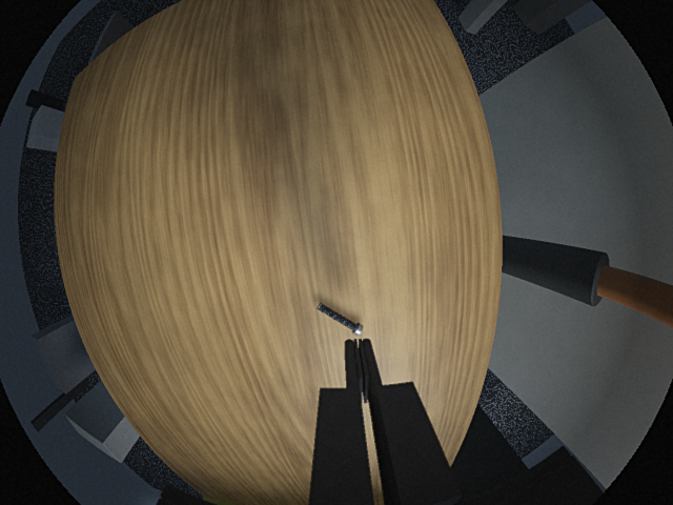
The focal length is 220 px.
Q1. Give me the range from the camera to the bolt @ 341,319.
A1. 15.7 centimetres

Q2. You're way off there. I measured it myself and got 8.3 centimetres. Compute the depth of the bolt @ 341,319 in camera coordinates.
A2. 8.3 centimetres

